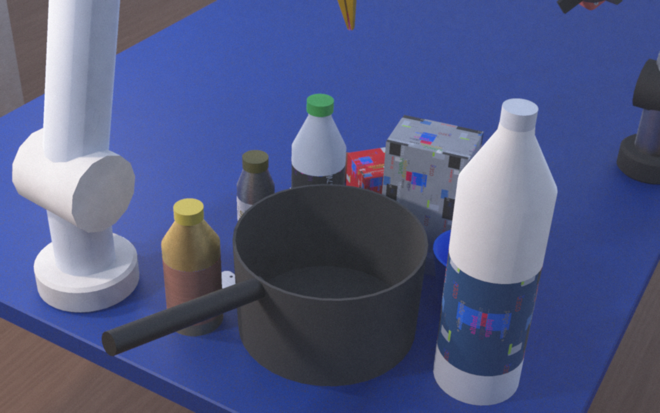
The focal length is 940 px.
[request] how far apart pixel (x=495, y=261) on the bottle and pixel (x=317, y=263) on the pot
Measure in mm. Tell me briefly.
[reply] Just about 312 mm.
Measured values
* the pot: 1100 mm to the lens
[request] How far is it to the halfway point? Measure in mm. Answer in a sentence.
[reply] Going by the figure you gave, it's 550 mm.
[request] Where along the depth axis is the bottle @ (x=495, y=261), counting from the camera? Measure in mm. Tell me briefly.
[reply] 832 mm.
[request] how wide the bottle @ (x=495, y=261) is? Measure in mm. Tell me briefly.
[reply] 85 mm
